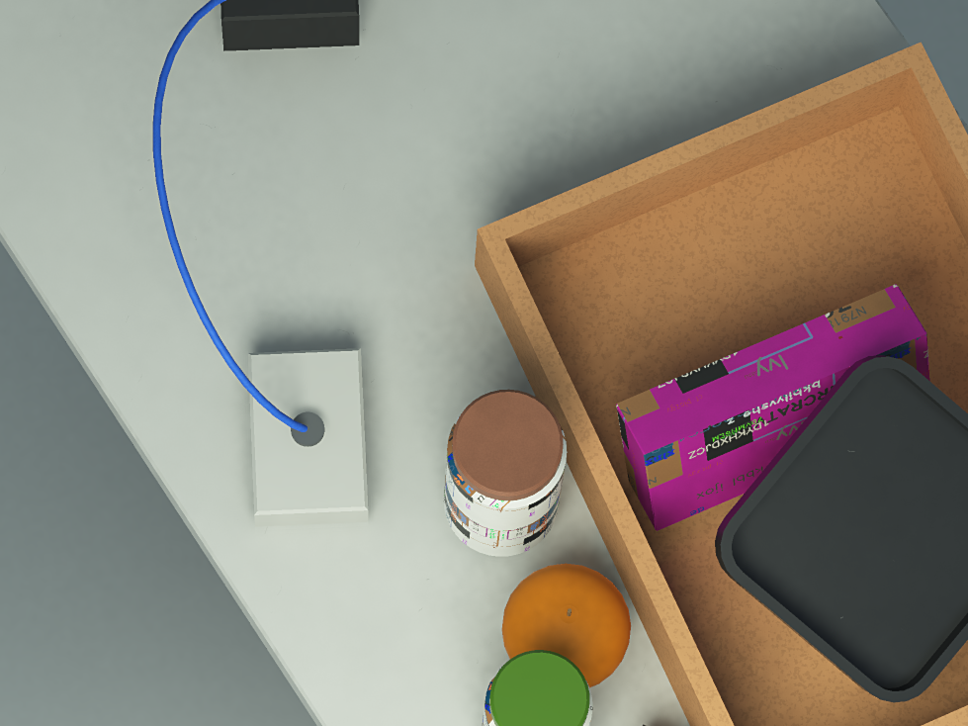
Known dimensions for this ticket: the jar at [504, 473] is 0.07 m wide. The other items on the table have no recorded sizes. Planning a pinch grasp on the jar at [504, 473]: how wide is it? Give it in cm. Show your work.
Real span = 7.0 cm (your figure)
No estimate is needed, so the answer is 7.0 cm.
